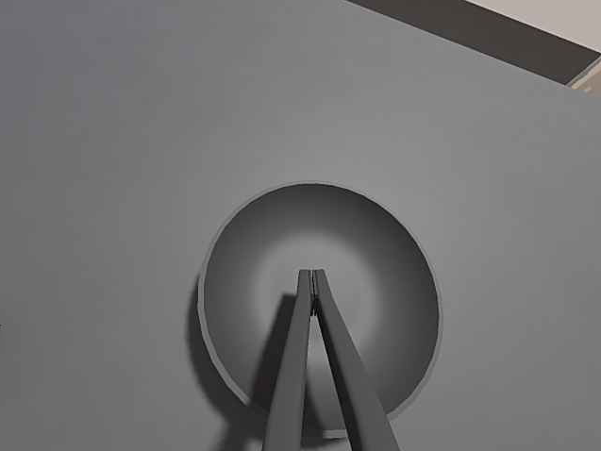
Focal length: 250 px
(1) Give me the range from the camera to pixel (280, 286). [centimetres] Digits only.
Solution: 17.6
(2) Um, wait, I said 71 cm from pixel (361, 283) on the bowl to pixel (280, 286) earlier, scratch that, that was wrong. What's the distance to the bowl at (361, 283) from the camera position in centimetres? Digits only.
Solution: 18.8
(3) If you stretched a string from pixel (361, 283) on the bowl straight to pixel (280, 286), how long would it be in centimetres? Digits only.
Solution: 6.2
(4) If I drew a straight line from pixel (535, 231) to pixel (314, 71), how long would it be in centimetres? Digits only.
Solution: 30.1
